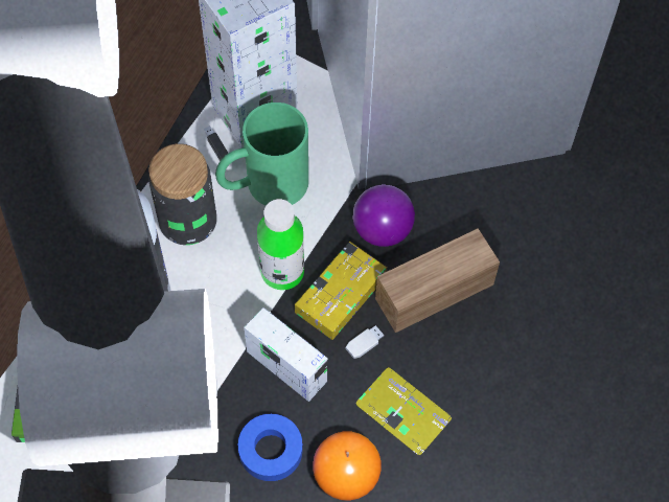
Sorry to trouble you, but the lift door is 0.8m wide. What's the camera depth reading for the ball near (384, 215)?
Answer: Approx. 1.39m
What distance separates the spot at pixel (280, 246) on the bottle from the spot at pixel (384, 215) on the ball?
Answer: Approx. 0.13m
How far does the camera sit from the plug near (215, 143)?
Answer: Approx. 1.49m
